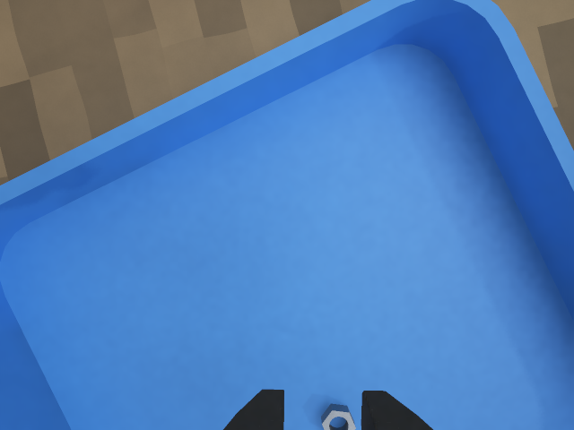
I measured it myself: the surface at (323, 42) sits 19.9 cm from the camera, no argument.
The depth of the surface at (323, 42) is 19.9 cm.
